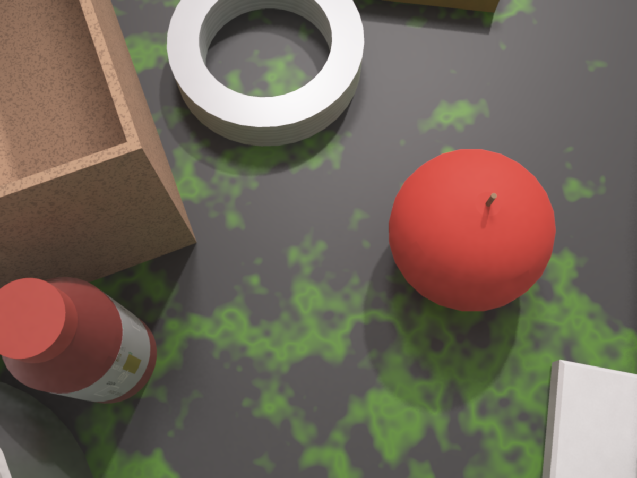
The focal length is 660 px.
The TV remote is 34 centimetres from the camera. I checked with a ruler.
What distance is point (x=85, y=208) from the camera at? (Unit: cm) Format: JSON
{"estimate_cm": 27.7}
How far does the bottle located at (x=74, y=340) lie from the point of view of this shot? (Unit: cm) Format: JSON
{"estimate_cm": 25.5}
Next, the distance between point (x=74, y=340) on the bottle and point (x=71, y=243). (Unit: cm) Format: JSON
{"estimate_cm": 6.4}
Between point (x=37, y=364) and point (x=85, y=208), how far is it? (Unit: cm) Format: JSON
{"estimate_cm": 6.6}
